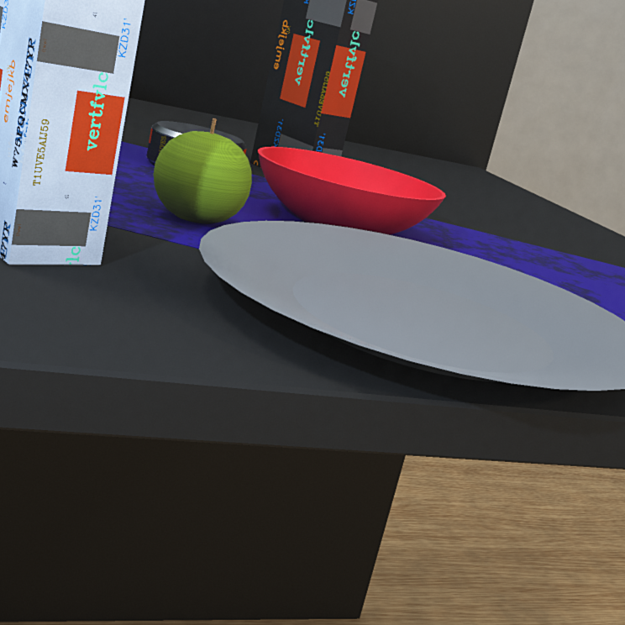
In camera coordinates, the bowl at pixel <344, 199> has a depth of 0.688 metres.
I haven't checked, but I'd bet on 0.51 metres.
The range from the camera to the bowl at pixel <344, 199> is 0.688 metres.
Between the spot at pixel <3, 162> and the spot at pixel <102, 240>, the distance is 0.064 metres.
